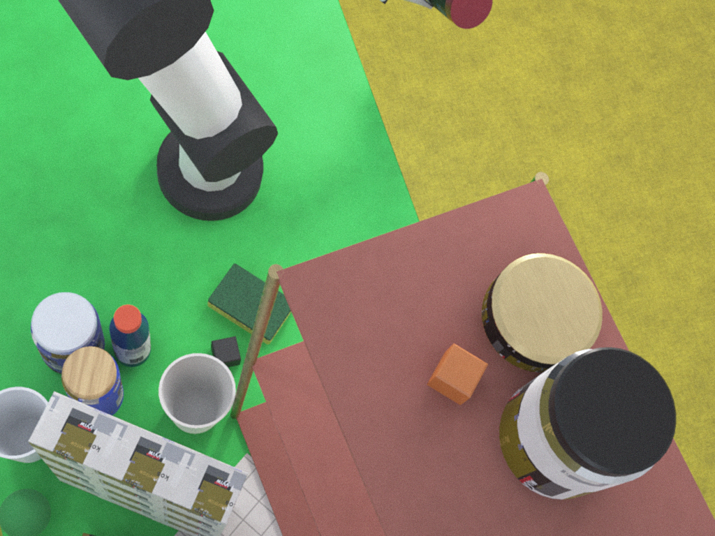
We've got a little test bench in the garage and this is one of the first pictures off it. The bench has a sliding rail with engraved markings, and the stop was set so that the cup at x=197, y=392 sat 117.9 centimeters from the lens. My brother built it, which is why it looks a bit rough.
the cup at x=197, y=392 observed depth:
117.9 centimeters
